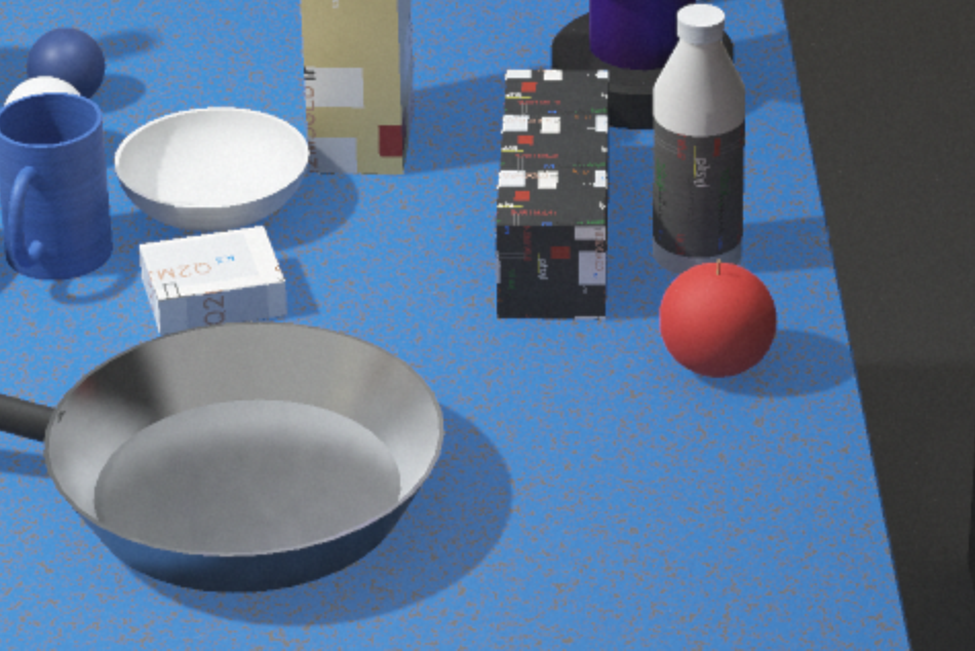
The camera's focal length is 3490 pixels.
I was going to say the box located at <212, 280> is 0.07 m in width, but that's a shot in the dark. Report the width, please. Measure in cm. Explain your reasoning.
Depth ≈ 227.2 cm
Endpoints: (146, 290), (280, 270)
Size in the image = √((280 - 146)² + (290 - 270)²) = 135 px
True size = depth · size in the image / focal length = 227.2 · 135 / 3490 = 8.8 cm
